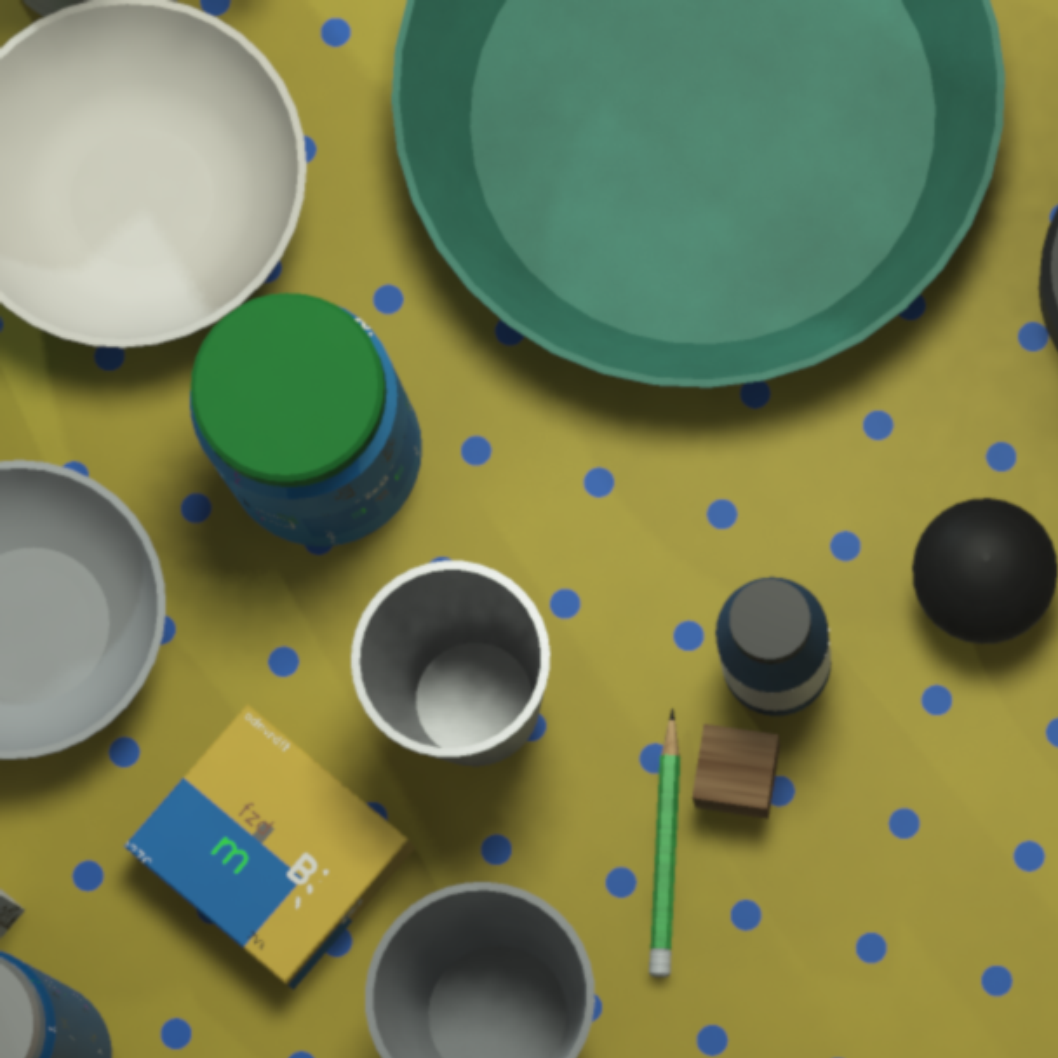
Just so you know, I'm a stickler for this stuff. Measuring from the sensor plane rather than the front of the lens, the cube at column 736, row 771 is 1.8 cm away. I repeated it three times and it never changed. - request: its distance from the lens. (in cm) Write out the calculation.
1.8 cm can't be right, so I'll go by the picture.
True span ≈ 2.9 cm
Edges: (698, 765), (774, 777)
Span in the image = √((774 - 698)² + (777 - 765)²) = 77 px
Focal length ≈ 4620 px
Distance from the camera = focal length · true span / span in the image = 4620 · 2.9 / 77 = 174.0 cm
